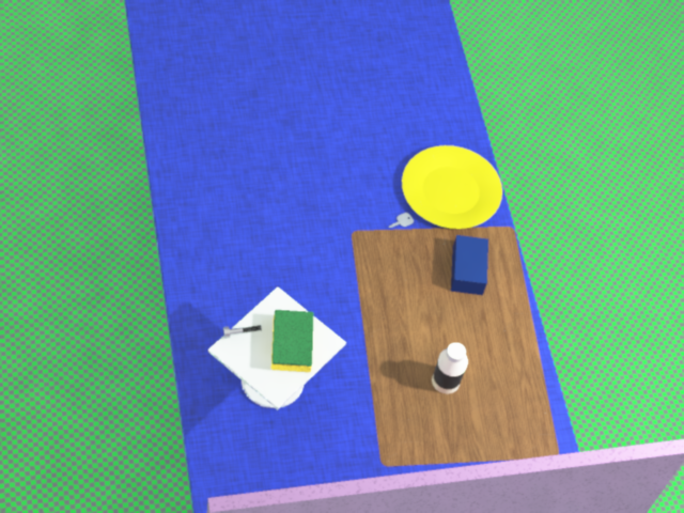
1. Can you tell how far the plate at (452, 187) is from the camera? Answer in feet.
8.9 feet.
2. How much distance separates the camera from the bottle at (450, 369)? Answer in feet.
7.9 feet.
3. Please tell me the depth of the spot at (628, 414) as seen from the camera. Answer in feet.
11.4 feet.
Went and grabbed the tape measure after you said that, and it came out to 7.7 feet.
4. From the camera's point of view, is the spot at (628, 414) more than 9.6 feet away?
No.
